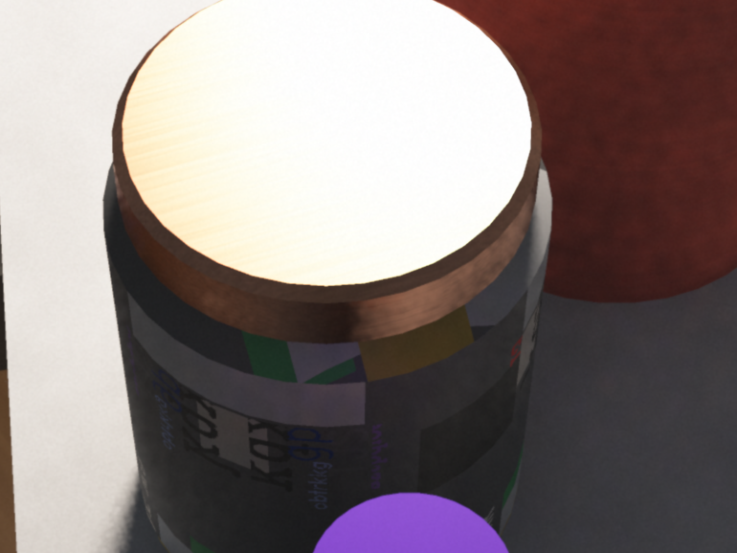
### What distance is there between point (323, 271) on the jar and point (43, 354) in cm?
14 cm

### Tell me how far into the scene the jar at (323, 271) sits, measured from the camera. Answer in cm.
32.8 cm

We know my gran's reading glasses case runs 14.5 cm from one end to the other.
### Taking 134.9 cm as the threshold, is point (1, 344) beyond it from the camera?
No

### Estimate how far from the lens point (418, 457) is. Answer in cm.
36.4 cm

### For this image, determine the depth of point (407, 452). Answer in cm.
36 cm

